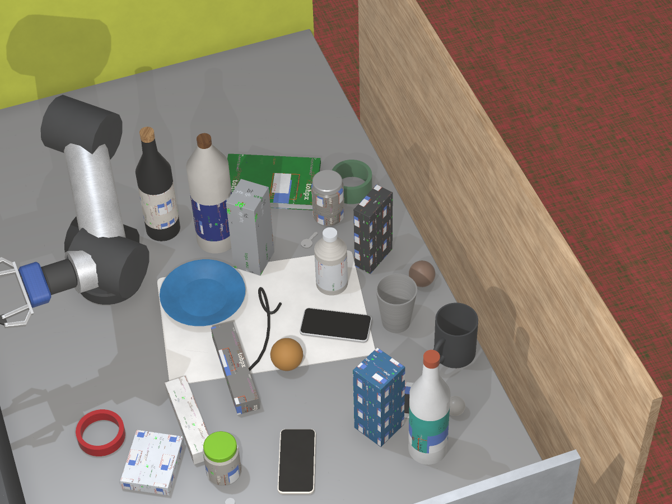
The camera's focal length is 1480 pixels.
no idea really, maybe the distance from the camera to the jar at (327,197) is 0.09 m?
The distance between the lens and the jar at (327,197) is 3.19 m.
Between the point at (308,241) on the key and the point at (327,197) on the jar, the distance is 0.11 m.
